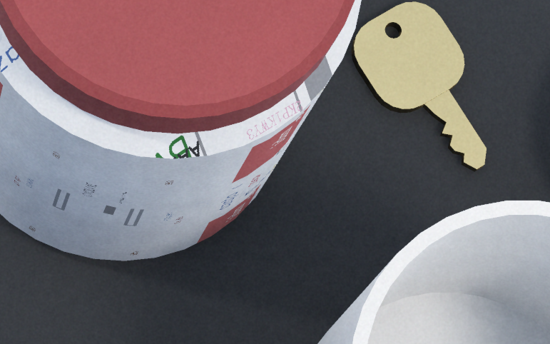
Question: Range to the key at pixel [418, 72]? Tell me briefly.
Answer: Approximately 67.1 cm.

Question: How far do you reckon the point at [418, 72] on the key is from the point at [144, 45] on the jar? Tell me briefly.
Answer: Around 14.1 cm.

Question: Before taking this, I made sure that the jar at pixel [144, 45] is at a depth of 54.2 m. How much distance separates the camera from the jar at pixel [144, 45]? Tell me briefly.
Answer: I think there's been a mix-up: it looks like 54.2 cm, not 54.2 m.

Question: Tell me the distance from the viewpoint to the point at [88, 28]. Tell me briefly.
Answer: About 54.1 cm.

